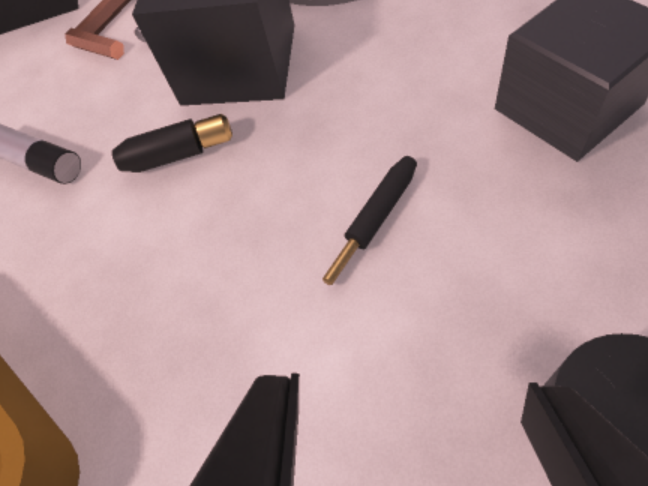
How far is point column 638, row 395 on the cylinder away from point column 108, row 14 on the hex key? 27.8 cm
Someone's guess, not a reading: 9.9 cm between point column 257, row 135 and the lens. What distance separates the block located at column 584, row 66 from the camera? 16 cm
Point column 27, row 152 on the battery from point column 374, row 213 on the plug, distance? 14.5 cm
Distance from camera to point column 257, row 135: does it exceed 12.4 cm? yes
